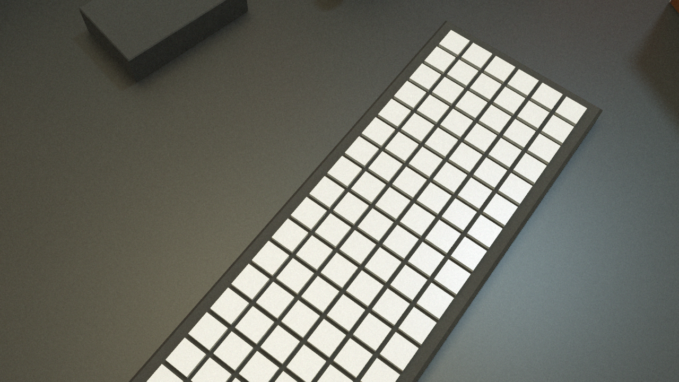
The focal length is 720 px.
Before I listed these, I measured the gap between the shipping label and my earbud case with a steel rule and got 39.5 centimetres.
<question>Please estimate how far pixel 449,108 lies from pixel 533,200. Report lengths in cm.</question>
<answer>8.6</answer>
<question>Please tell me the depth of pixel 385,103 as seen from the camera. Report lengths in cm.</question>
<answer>49.7</answer>
